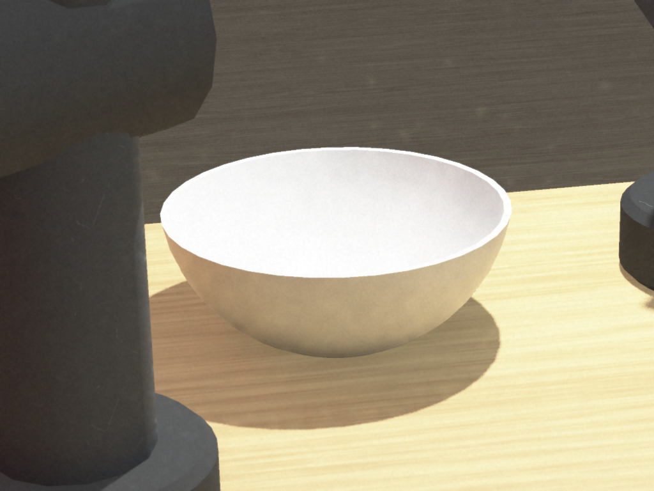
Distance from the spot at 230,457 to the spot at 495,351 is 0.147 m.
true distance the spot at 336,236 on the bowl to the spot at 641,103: 2.273 m.
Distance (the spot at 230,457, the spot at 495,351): 0.147 m.
